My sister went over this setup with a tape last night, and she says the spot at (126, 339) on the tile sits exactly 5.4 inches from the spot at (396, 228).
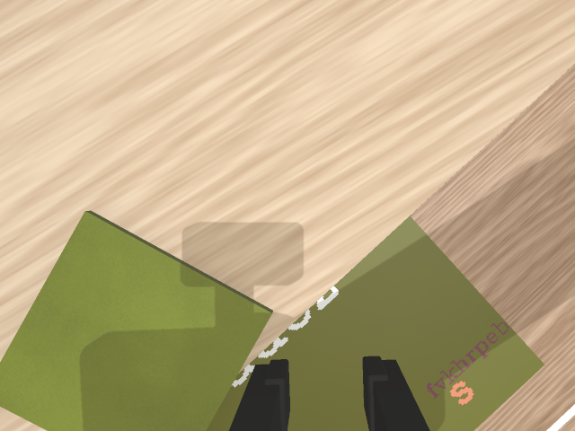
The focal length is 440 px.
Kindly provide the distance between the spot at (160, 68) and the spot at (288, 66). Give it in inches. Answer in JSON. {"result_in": 2.4}
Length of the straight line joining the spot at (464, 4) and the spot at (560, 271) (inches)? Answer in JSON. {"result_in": 5.5}
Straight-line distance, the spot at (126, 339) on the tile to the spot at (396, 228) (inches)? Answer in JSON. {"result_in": 5.4}
